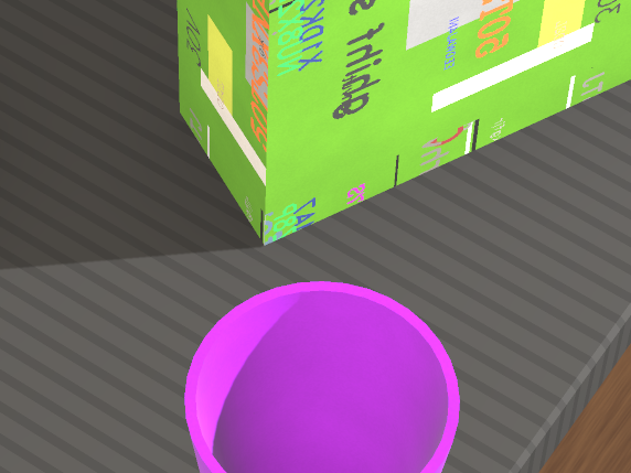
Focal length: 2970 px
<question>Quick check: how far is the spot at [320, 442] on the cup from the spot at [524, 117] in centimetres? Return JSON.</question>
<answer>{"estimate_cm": 15}</answer>
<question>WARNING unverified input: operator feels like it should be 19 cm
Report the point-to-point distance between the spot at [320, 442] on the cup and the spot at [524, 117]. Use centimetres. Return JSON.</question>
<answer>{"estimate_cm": 15}</answer>
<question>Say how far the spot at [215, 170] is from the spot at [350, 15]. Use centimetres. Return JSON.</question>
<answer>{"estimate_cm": 11.4}</answer>
